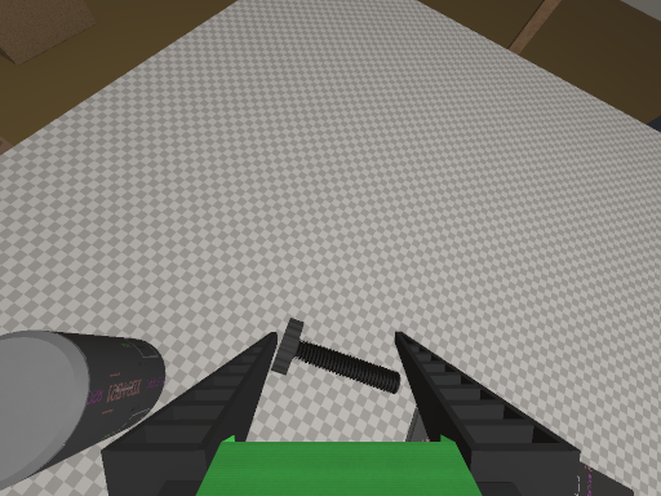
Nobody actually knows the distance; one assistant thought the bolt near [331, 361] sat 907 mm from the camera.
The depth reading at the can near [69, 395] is 138 mm.
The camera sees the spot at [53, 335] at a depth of 149 mm.
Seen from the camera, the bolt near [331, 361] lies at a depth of 238 mm.
